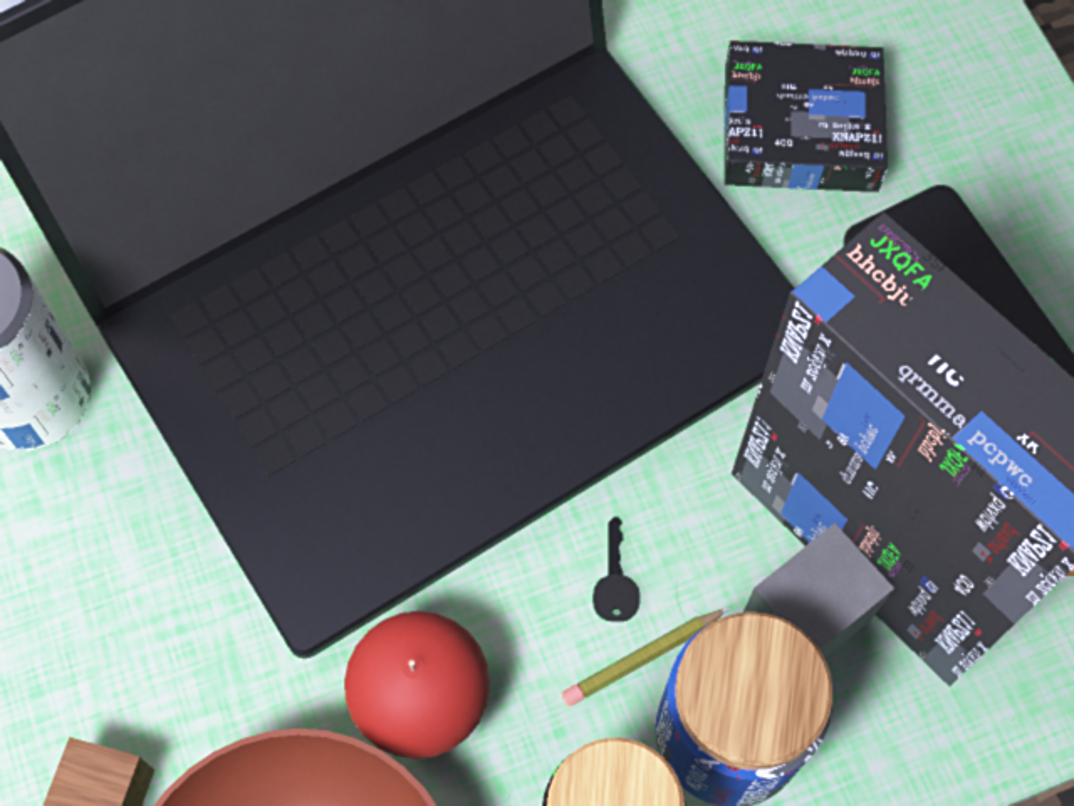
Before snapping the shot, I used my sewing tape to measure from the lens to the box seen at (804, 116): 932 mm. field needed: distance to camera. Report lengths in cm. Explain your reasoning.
Depth ≈ 93.2 cm (your figure)
No estimate is needed, so the answer is 93.2 cm.
